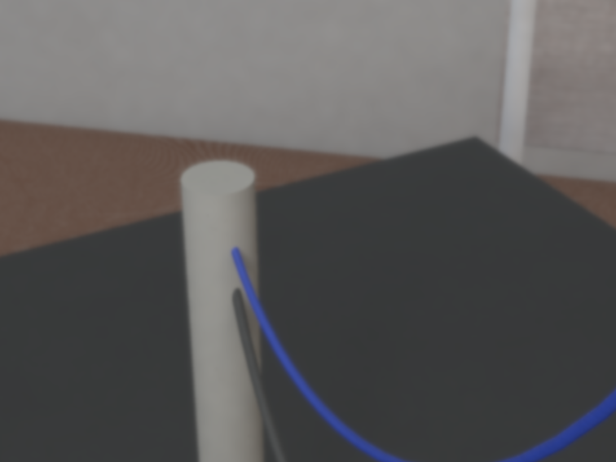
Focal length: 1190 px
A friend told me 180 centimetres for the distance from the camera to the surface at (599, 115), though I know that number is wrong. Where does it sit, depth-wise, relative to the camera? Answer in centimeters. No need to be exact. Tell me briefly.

I'd estimate 144 centimetres.

